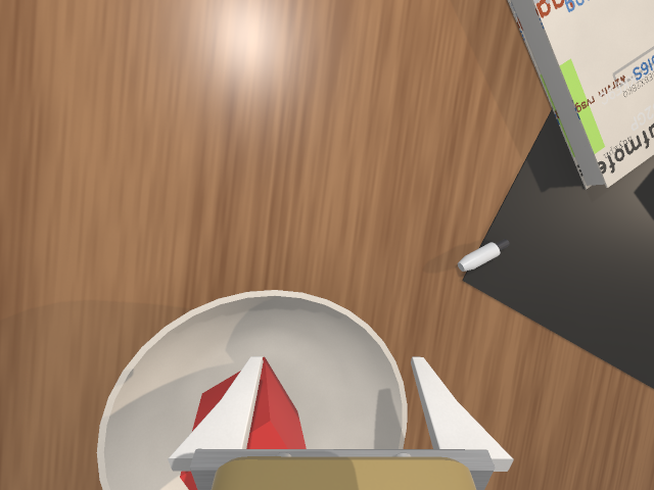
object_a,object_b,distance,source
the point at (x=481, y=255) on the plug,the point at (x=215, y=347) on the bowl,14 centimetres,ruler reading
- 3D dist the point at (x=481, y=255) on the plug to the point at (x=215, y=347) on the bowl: 14 centimetres.
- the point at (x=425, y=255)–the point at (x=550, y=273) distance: 8 centimetres.
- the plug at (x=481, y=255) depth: 17.6 centimetres.
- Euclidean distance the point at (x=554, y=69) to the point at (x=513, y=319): 13.5 centimetres.
